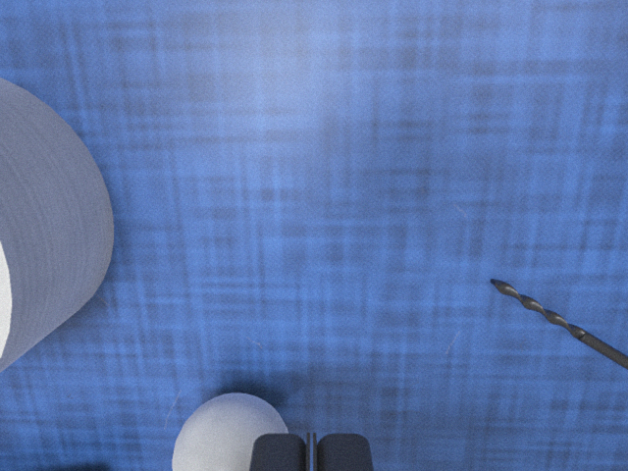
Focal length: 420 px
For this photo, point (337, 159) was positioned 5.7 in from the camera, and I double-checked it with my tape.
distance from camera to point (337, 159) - 5.7 in
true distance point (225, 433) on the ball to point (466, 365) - 3.7 in
